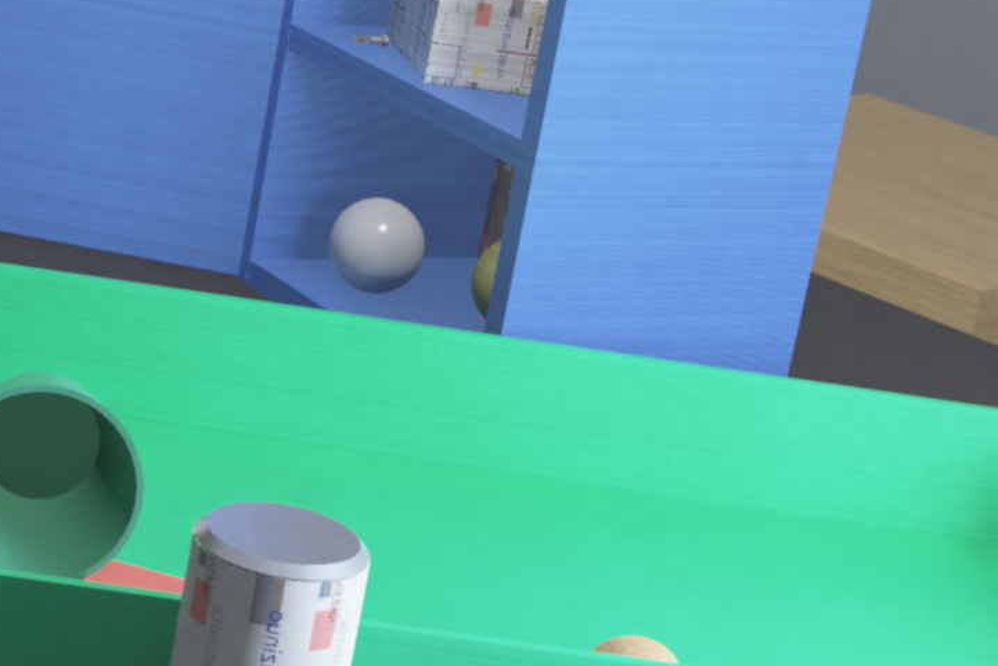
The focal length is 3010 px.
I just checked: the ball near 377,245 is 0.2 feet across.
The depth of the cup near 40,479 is 5 feet.
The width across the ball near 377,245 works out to 0.2 feet.
